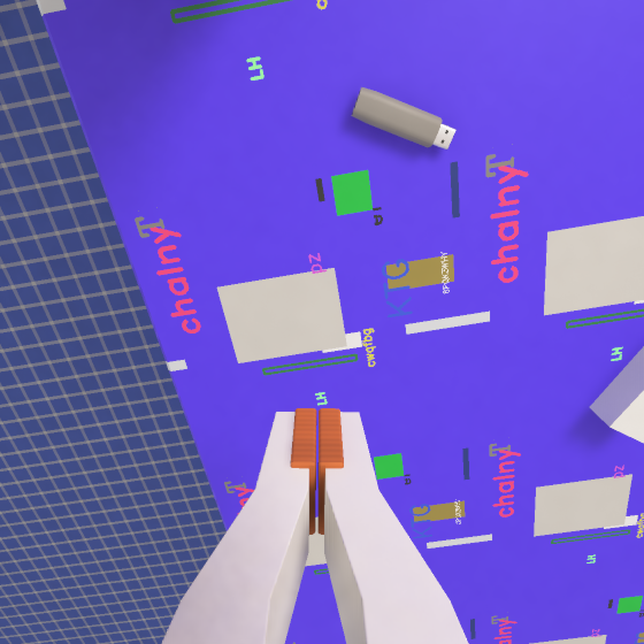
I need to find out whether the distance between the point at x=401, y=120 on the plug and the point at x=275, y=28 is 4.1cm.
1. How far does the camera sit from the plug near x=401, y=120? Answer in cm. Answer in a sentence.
The plug near x=401, y=120 sits about 16.1 centimeters away.
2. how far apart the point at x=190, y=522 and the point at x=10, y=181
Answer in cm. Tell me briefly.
Around 119.9 centimeters, point to point.
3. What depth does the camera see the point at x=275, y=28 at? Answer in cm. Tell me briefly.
15.5 centimeters, roughly.
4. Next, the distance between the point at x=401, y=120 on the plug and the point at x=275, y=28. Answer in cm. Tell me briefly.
About 5.7 centimeters.
